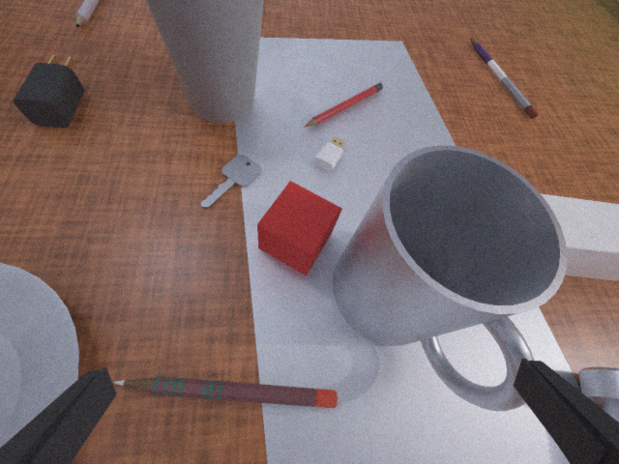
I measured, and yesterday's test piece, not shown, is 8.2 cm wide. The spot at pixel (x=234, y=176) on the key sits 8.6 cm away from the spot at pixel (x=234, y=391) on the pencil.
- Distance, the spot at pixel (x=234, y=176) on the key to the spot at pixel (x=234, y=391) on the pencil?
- 8.6 cm
